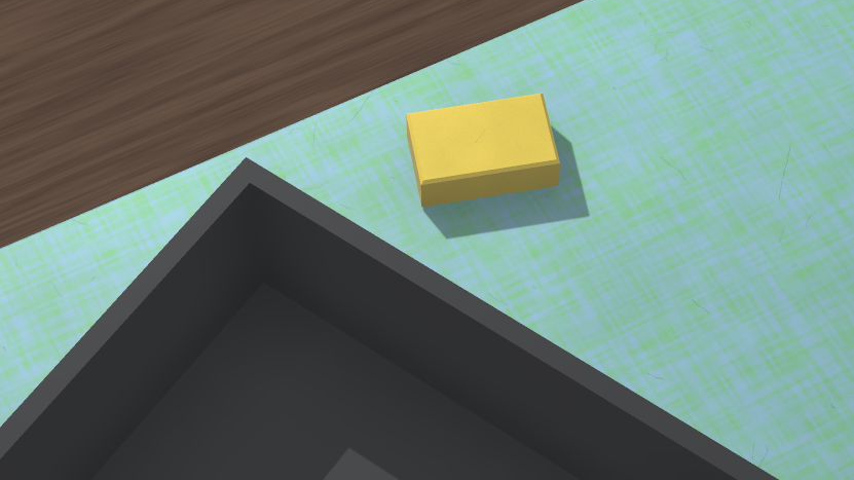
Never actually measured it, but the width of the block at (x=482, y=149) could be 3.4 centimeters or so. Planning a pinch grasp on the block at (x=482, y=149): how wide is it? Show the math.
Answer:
Distance from the camera ≈ 100.6 cm
Endpoints: (476, 102), (490, 195)
Span in pixels = sqrt((490 - 476)^2 + (195 - 102)^2) = 94 px
Focal length ≈ 2470 px
True span = distance from the camera * span in pixels / focal length = 100.6 * 94 / 2470 = 3.8 cm
